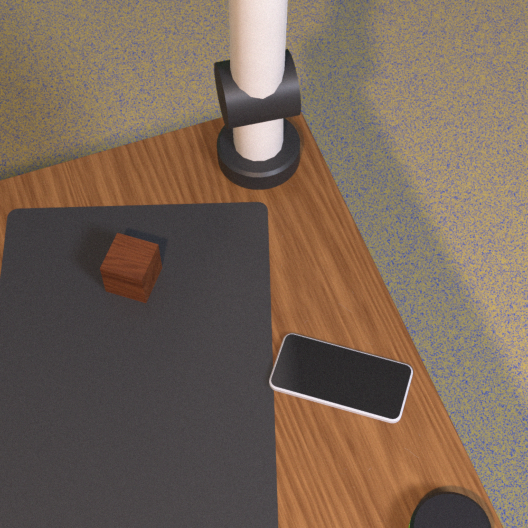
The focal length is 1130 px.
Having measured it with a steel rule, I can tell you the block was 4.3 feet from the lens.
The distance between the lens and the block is 4.3 feet.
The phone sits 4.2 feet from the camera.
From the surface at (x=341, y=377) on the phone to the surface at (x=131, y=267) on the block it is 0.9 feet.
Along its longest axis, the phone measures 0.5 feet.
